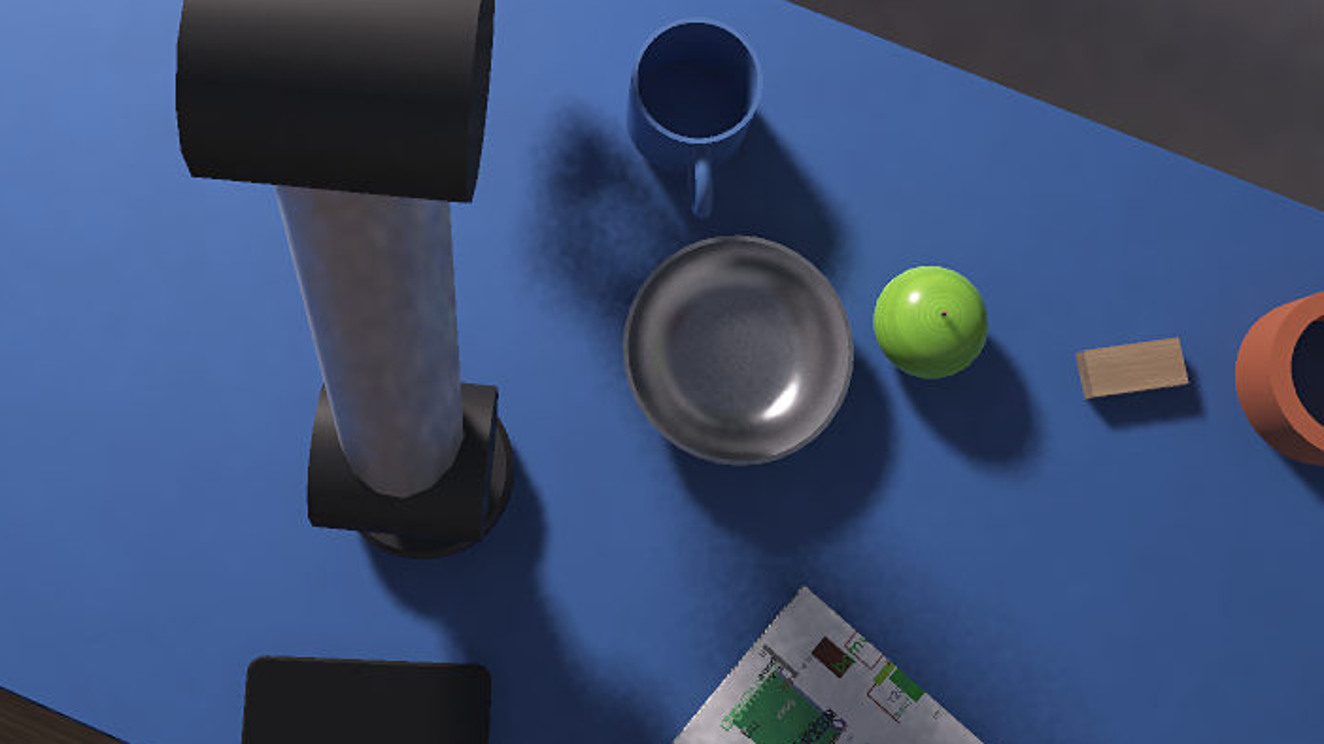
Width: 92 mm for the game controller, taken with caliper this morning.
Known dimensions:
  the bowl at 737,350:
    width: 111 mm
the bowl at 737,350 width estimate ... 111 mm.
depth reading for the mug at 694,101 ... 828 mm.
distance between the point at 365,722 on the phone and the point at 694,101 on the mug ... 347 mm.
